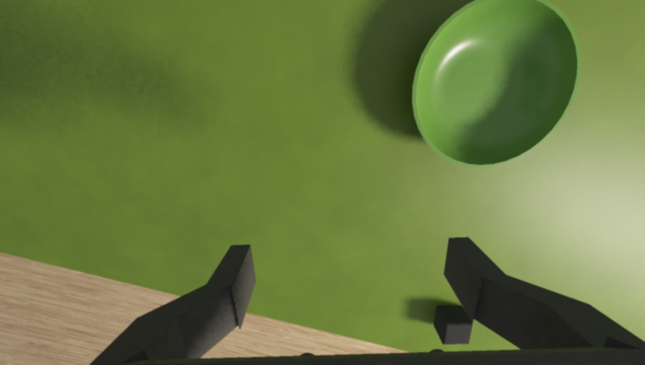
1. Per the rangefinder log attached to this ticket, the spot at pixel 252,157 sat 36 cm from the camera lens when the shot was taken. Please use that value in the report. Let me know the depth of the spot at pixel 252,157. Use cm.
36 cm
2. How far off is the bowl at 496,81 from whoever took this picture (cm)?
33 cm
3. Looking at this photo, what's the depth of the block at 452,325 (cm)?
40 cm
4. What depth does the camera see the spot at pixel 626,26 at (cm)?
32 cm
